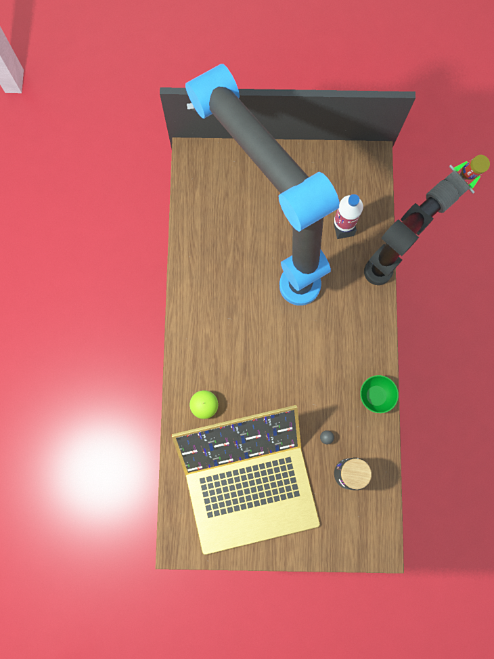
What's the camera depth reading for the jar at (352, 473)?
1.83 m
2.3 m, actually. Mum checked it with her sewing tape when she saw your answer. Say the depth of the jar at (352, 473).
2.3 m
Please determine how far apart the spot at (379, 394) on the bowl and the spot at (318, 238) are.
0.72 m
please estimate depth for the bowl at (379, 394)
2.52 m
